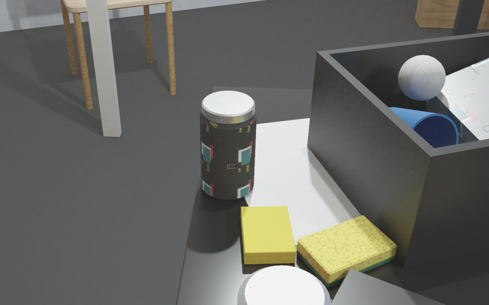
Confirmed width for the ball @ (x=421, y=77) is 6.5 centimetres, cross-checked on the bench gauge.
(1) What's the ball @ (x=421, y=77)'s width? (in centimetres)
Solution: The width of the ball @ (x=421, y=77) is 6.5 centimetres.
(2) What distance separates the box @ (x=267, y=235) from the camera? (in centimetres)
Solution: The box @ (x=267, y=235) sits 73.2 centimetres from the camera.
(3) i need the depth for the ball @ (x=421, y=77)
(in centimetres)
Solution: The depth of the ball @ (x=421, y=77) is 80.7 centimetres.
